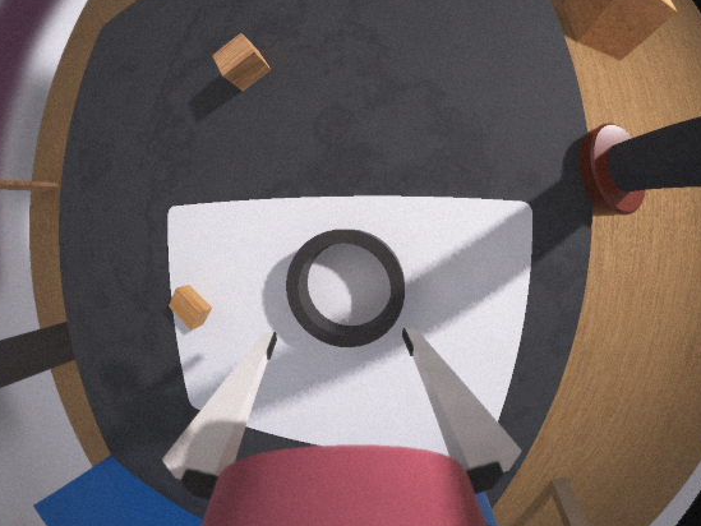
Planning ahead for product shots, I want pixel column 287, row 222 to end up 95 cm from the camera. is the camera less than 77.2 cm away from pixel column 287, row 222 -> Yes
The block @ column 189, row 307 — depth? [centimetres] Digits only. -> 25.4
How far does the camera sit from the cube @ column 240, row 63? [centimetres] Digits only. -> 20
